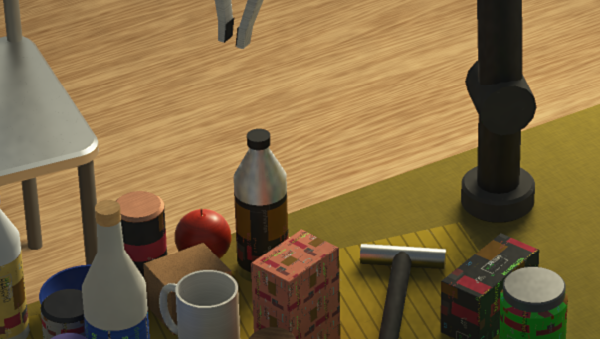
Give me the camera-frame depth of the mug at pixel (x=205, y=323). About 3.11 metres.
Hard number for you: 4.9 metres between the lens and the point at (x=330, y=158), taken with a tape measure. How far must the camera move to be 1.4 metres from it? 3.5 metres.
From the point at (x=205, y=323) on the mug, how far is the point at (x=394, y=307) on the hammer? About 0.25 metres.
